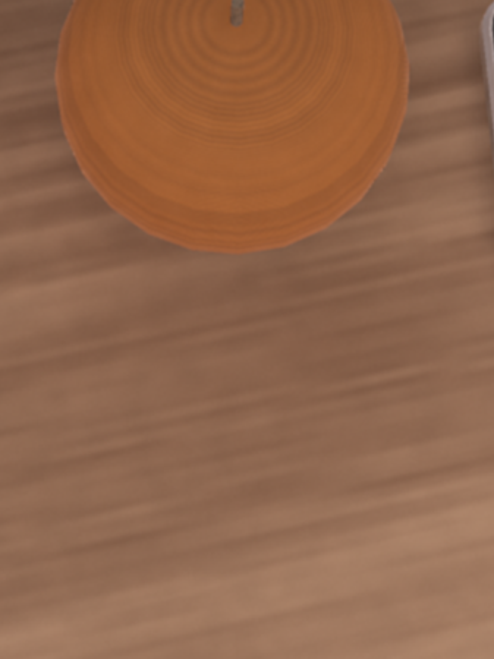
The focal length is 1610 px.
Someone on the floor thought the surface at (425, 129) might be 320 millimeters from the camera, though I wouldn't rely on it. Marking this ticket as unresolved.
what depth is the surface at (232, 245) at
about 343 millimeters
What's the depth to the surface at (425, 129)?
about 390 millimeters
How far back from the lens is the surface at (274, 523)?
about 373 millimeters
